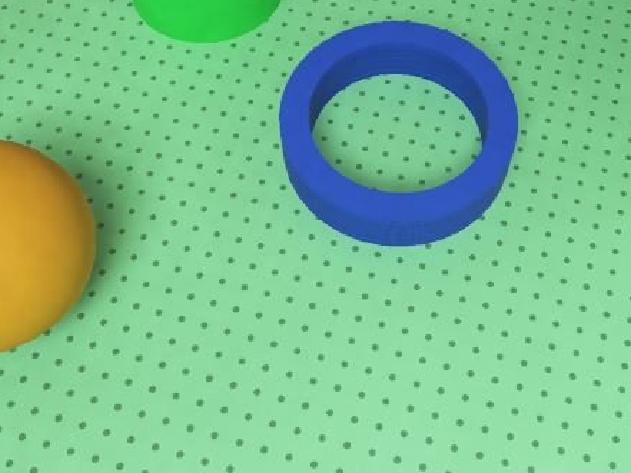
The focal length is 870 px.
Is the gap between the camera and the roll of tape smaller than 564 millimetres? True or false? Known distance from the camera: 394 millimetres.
True.

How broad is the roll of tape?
98 millimetres wide.

